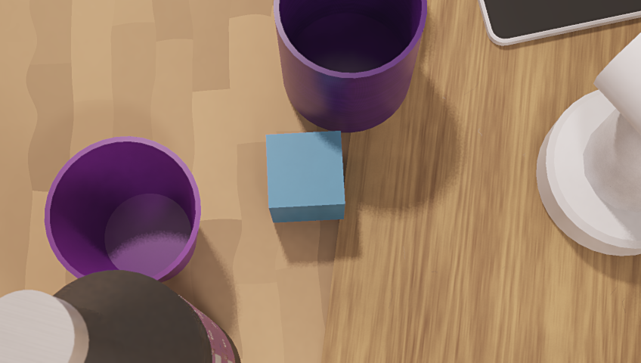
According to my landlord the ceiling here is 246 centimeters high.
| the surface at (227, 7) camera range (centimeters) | 63 |
